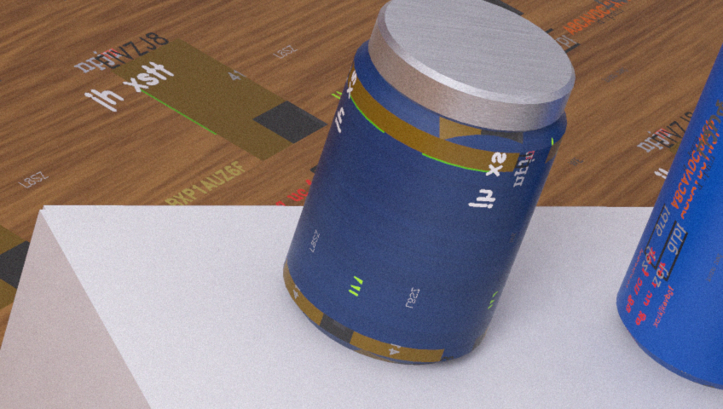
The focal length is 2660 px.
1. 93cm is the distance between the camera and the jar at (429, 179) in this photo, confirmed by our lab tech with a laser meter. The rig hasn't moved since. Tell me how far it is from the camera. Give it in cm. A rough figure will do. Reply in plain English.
93cm from the camera.
